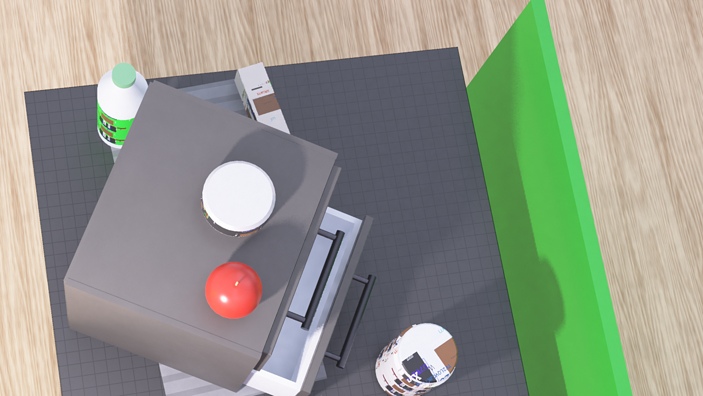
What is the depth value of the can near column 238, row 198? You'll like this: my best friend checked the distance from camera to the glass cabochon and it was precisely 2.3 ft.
5.3 ft
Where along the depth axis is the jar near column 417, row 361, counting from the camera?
5.8 ft
